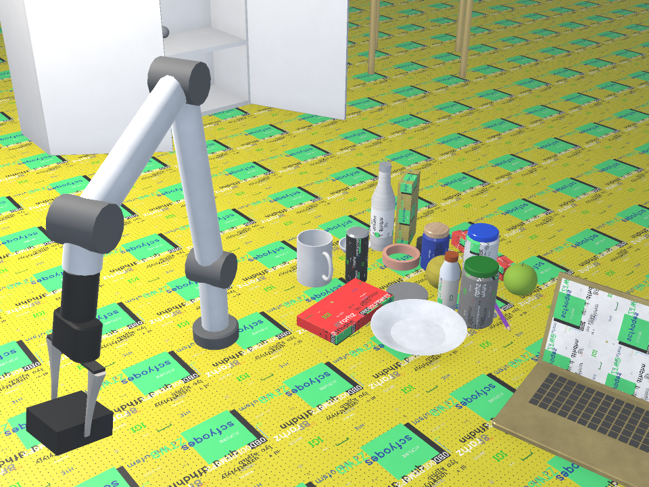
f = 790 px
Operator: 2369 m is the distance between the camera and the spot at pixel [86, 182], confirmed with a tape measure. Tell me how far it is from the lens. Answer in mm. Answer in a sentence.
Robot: About 2369 mm, going by the photo. Is 2369 m a typo?
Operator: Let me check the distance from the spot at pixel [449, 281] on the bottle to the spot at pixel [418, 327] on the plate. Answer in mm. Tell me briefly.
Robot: Straight line: 124 mm.
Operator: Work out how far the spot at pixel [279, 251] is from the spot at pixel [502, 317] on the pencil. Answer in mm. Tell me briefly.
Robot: Somewhere around 594 mm.
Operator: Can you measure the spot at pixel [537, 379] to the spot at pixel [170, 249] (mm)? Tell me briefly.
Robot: About 970 mm apart.
